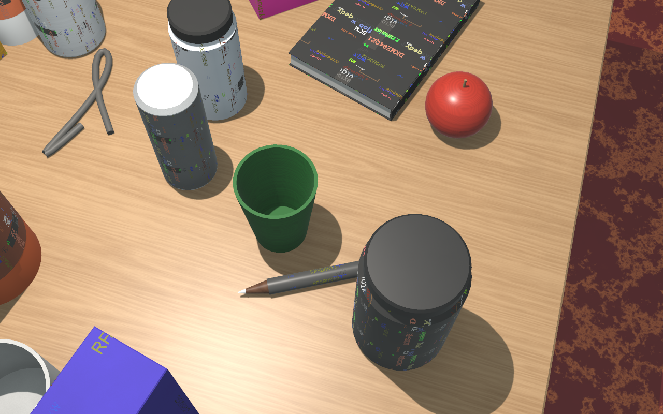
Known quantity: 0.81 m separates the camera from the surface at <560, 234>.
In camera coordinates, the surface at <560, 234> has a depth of 0.81 m.
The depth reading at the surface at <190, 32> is 0.735 m.
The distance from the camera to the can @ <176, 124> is 0.711 m.
